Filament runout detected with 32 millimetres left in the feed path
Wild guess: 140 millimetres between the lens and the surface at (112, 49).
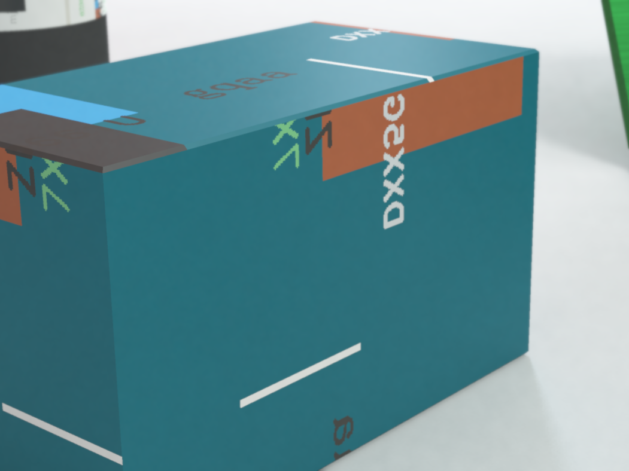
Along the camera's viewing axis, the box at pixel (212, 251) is 244 millimetres out.
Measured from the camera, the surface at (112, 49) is 753 millimetres away.
